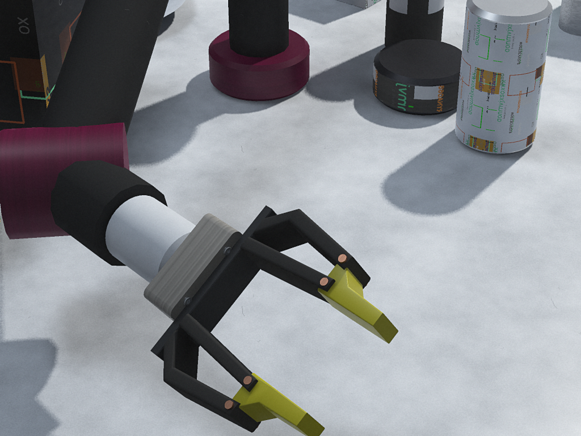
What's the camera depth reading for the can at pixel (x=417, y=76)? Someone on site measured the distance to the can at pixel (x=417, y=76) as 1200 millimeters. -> Depth: 1200 millimeters.
